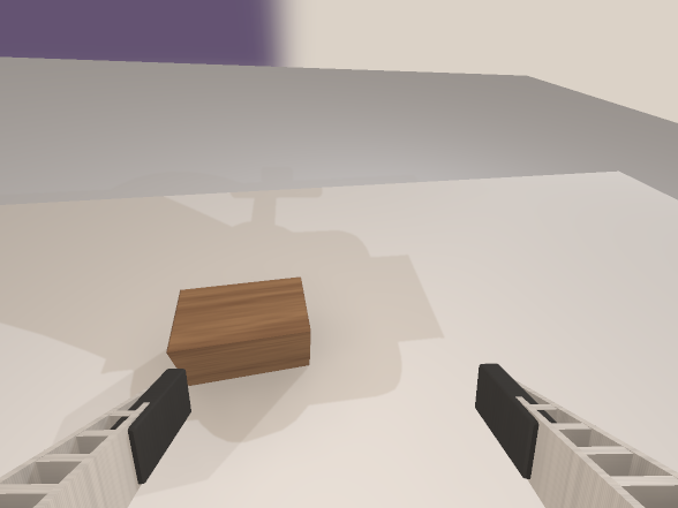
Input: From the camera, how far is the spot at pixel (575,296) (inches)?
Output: 7.2 in
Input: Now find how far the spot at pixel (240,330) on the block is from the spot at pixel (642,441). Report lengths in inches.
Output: 7 in
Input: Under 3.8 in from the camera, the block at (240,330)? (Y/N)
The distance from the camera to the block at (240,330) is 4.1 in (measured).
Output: N
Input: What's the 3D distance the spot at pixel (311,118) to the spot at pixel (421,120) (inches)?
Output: 37.4 in
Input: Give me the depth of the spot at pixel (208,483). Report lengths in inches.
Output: 3.7 in
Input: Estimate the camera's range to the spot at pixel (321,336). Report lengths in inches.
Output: 5.5 in
